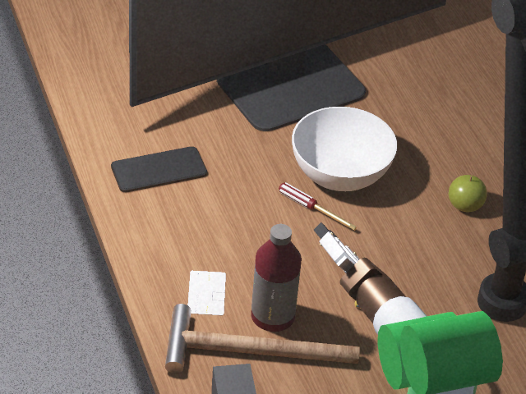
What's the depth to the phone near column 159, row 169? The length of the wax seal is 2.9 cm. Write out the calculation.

Actual size ≈ 14.6 cm
Opposite edges: (115, 177), (202, 160)
Size in the image = √((202 − 115)² + (177 − 160)²) = 89 px
Focal length ≈ 1530 px
Distance = focal length × actual size / size in the image = 1530 × 14.6 / 89 = 251.0 cm
